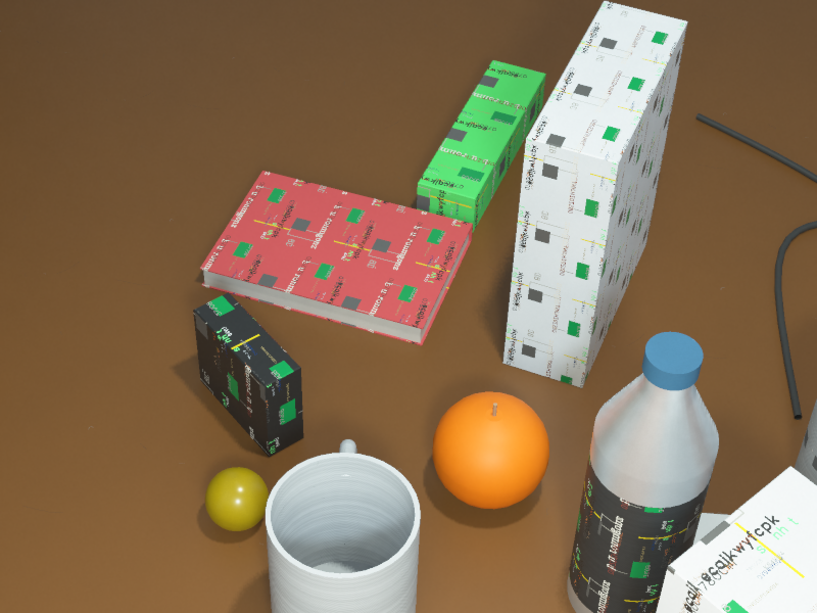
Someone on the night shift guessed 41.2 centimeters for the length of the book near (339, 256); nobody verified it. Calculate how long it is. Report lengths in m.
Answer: roughly 0.173 m
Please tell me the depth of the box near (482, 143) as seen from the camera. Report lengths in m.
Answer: roughly 1.2 m
